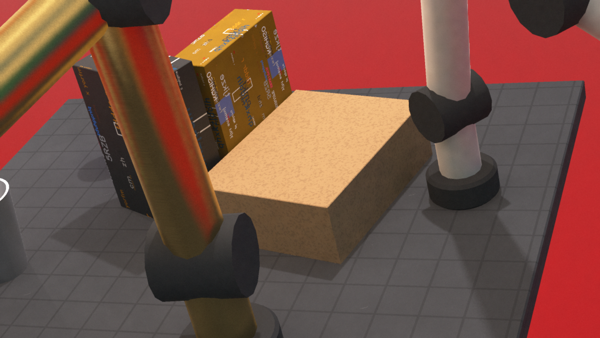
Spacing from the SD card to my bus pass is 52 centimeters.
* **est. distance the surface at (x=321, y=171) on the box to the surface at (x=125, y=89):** 39.6 centimeters
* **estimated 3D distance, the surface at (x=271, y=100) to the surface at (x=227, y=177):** 16.2 centimeters
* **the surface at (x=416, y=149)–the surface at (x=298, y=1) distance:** 282.7 centimeters
